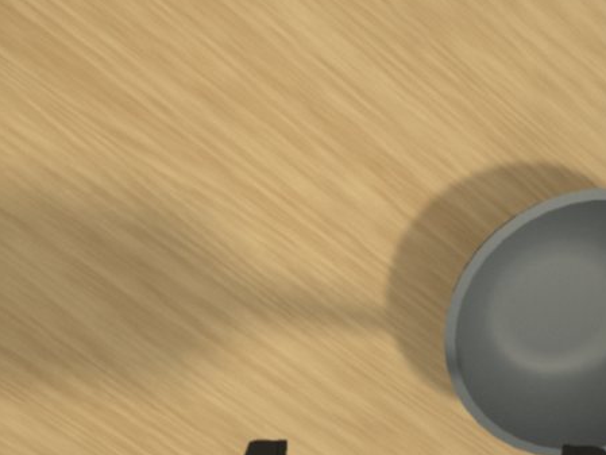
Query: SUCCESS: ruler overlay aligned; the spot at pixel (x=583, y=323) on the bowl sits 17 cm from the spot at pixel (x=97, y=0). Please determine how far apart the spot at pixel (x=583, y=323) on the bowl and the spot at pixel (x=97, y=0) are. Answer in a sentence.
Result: Measured in 3D, the distance from the spot at pixel (x=583, y=323) on the bowl to the spot at pixel (x=97, y=0) is 17 cm.
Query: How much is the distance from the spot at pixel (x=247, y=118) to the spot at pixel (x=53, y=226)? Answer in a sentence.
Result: A string stretched from the spot at pixel (x=247, y=118) to the spot at pixel (x=53, y=226) would measure 6.6 cm.
